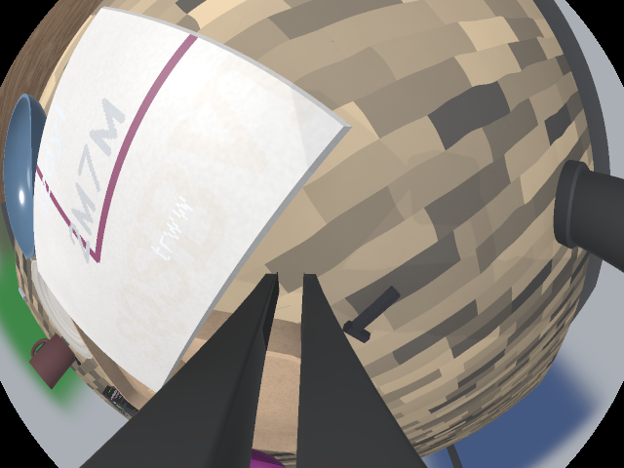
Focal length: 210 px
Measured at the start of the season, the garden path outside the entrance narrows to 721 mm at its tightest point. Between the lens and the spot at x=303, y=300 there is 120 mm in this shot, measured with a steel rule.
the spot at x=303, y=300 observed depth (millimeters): 120
